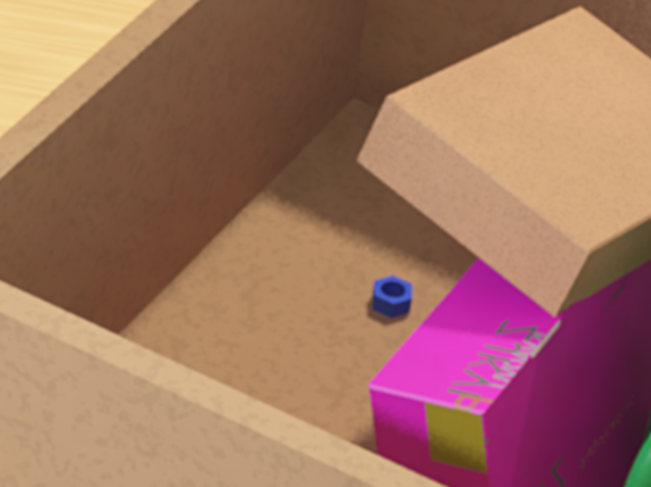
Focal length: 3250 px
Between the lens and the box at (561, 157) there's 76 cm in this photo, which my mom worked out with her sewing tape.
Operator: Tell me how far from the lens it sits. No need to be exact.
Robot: 76 cm
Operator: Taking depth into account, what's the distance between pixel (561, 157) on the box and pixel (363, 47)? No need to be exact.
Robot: 16 cm
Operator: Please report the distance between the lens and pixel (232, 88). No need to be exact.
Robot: 83 cm
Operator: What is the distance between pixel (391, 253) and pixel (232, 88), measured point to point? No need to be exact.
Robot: 7 cm
